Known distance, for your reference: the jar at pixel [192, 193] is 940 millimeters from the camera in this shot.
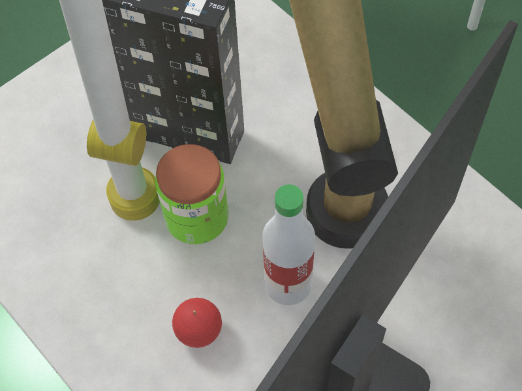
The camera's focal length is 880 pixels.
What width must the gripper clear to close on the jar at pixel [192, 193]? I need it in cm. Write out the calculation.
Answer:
Distance from the camera: about 94.0 cm (from the question)
Edges: (159, 202), (225, 186)
Apparent span = sqrt((225 - 159)^2 + (202 - 186)^2) = 68 px
Physical span = distance from the camera * apparent span / focal length = 94.0 * 68 / 880 = 7.3 cm
